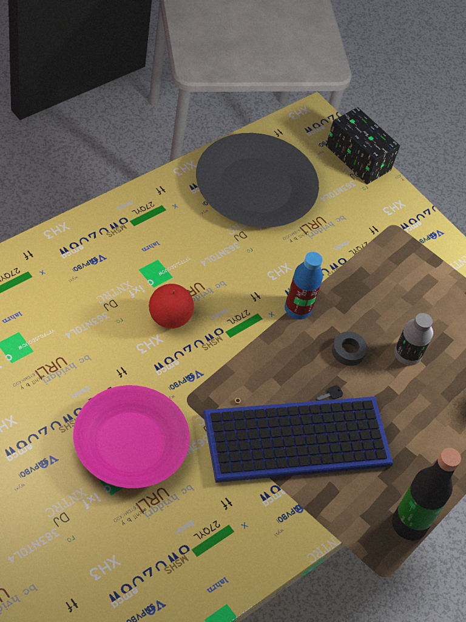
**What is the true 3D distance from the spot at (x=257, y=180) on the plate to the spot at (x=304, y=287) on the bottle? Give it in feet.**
1.1 feet

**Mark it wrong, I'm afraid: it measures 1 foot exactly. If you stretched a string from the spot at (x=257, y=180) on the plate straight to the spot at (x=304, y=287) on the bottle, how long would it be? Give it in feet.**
1 foot

